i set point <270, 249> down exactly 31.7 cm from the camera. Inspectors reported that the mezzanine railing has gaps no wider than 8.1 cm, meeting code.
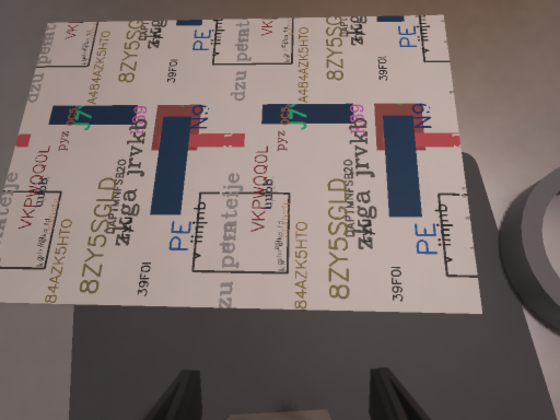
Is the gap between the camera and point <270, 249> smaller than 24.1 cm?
no
